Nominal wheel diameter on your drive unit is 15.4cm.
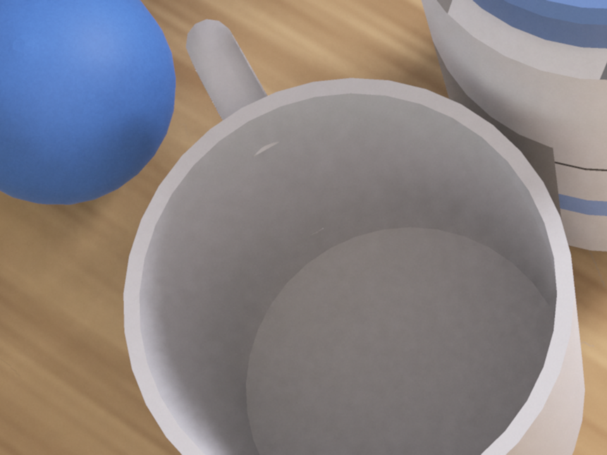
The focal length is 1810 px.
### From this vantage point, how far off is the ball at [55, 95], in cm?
40.3cm

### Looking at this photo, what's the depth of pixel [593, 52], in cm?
30.3cm

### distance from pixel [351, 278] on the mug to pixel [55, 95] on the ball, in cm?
8.4cm

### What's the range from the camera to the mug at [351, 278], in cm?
43.3cm

